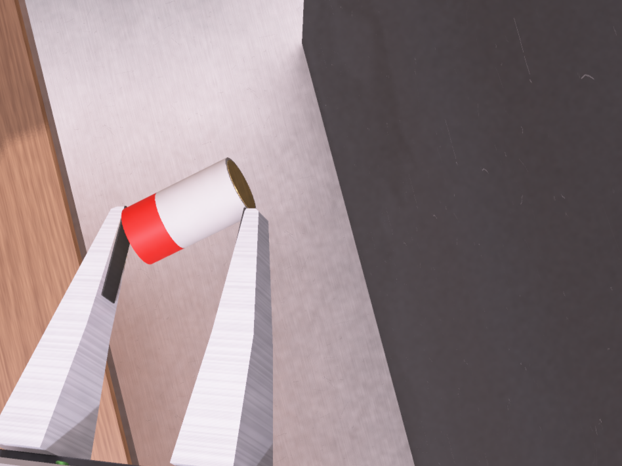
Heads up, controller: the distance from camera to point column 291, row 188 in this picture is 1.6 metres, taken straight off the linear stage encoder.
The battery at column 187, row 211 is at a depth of 0.481 metres.
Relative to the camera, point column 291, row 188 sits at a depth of 1.6 metres.
